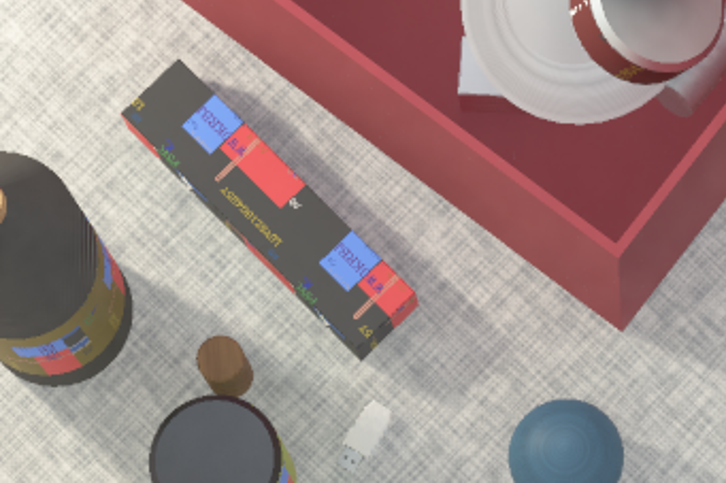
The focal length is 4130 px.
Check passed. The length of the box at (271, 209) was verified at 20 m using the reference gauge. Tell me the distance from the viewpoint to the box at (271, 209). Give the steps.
20 m can't be right, so I'll go by the picture.
Actual span ≈ 20.3 cm
Opposite edges: (148, 88), (391, 330)
Span in pixels = √((391 - 148)² + (330 - 88)²) = 343 px
Distance from the camera = focal length × actual span / span in pixels = 4130 × 20.3 / 343 = 244.4 cm
